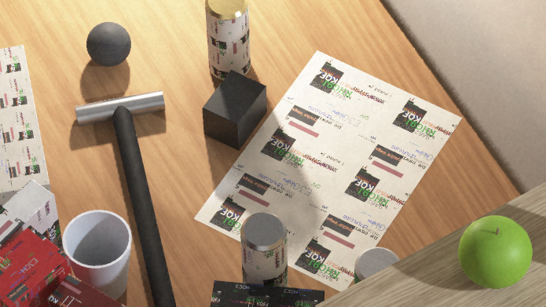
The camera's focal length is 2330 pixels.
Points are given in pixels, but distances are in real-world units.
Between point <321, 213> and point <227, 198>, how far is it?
Approx. 0.12 meters
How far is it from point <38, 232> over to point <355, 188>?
Approx. 0.42 meters
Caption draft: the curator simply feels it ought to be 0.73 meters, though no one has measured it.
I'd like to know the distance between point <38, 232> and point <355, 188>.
Approx. 0.42 meters
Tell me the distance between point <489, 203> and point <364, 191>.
Approx. 0.15 meters
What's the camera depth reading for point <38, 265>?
Approx. 2.59 meters
